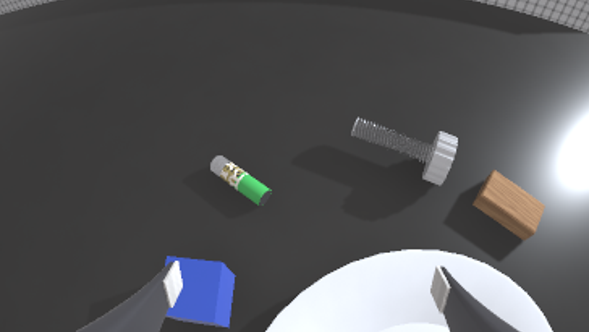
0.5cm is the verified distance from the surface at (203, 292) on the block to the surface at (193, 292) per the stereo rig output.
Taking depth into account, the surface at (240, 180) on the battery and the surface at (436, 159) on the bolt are 11.6cm apart.
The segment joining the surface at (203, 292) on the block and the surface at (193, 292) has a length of 0.5cm.
